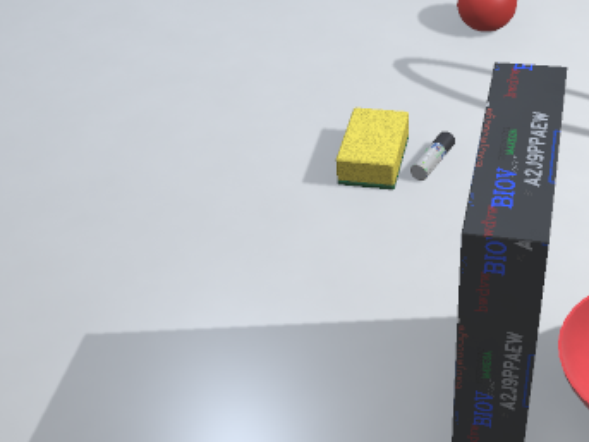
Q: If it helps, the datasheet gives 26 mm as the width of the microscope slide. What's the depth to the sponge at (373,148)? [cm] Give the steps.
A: True size ≈ 7.2 cm
Opposite edges: (340, 145), (405, 151)
Size in pixels = √((405 - 340)² + (151 - 145)²) = 65 px
Focal length ≈ 1030 px
Depth = focal length × true size / size in pixels = 1030 × 7.2 / 65 = 114.1 cm
